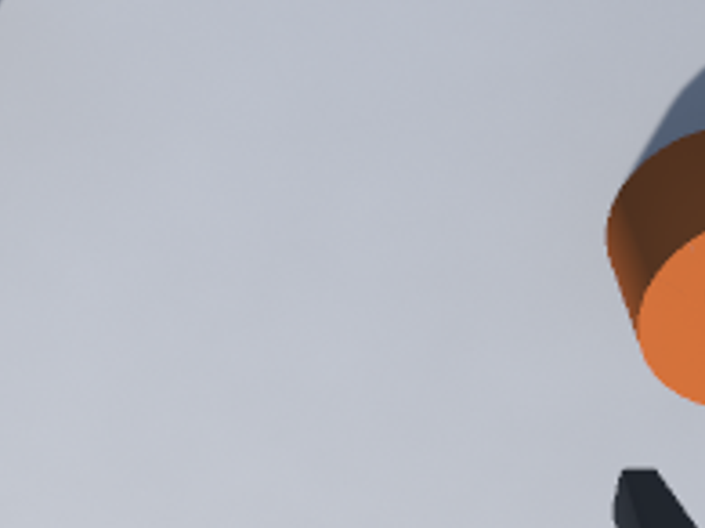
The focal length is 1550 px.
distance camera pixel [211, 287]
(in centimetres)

Roughly 25.2cm from the viewpoint.

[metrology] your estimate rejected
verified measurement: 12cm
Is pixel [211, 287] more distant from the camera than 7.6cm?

yes

